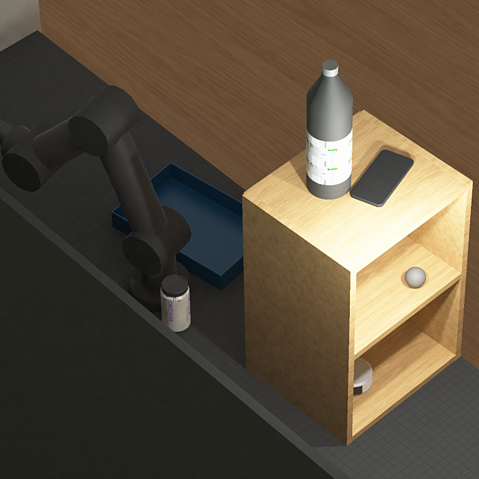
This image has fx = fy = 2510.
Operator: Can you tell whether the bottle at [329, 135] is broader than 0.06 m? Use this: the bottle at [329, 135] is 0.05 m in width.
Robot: nope
